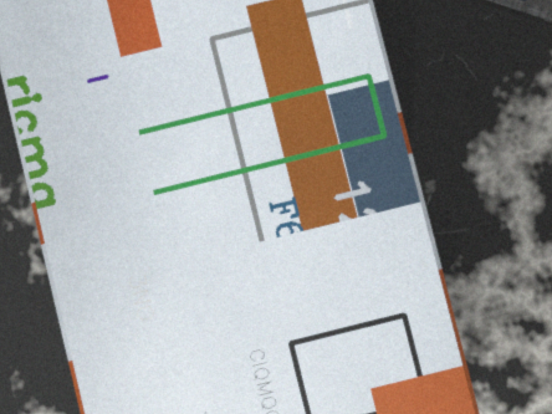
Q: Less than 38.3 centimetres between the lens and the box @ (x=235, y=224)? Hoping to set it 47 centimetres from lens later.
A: Yes
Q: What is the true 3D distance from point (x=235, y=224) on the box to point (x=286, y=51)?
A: 3 centimetres
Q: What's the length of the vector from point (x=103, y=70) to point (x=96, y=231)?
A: 2.7 centimetres
